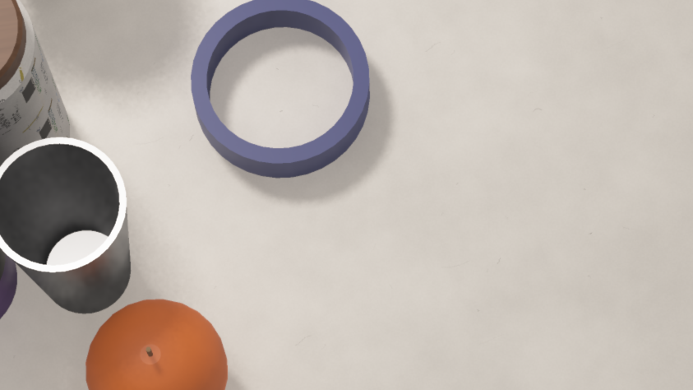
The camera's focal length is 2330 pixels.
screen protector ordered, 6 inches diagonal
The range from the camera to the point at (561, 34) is 49 inches.
